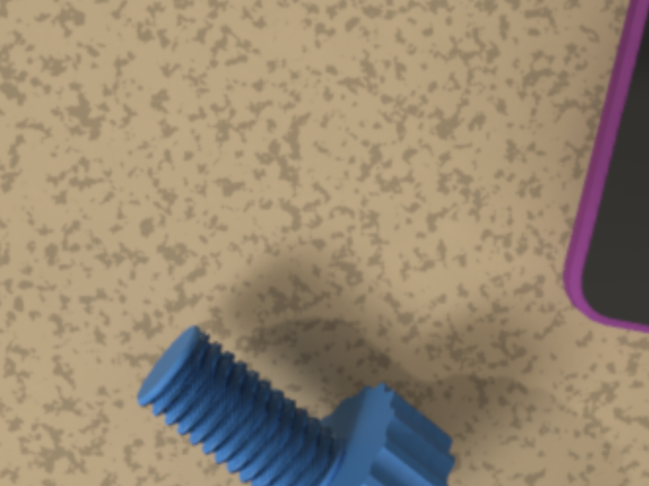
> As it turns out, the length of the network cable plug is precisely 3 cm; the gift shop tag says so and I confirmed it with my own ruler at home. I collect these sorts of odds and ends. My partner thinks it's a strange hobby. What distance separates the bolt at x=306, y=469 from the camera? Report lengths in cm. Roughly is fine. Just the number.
22
